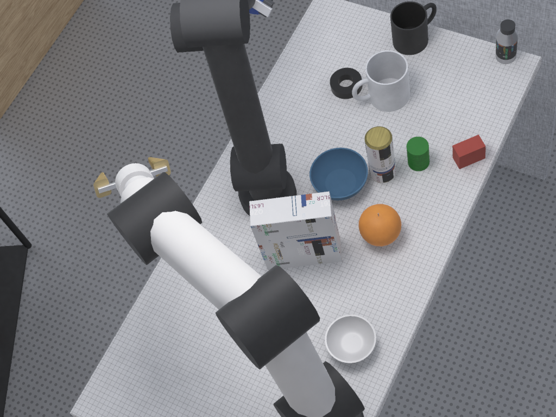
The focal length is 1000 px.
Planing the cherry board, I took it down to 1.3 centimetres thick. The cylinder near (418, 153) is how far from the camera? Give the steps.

True size: about 4.2 cm
Edges: (407, 154), (429, 153)
Size in pixels = sqrt((429 - 407)^2 + (154 - 153)^2) = 22 px
Depth = focal length * true size / size in pixels = 1000 * 4.2 / 22 = 190.9 cm
